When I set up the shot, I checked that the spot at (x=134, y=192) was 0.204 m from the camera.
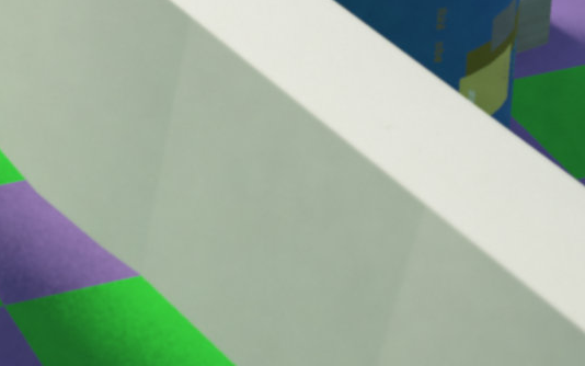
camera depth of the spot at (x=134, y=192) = 0.204 m
